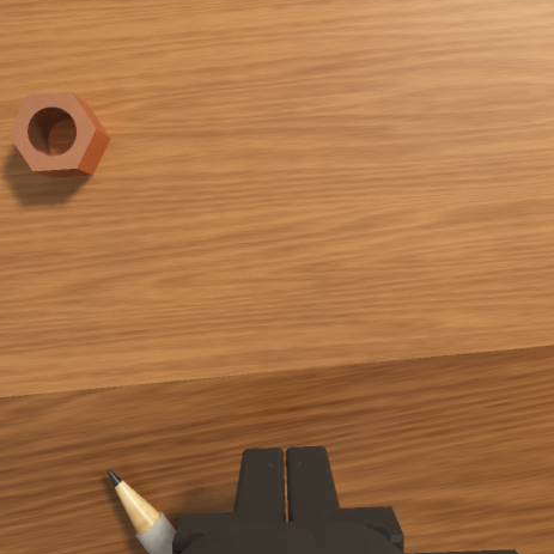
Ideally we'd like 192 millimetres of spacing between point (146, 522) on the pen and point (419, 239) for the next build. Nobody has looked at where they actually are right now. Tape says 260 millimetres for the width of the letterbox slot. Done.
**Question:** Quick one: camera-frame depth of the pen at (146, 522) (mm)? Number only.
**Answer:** 163

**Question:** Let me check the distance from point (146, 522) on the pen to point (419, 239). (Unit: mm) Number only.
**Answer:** 140

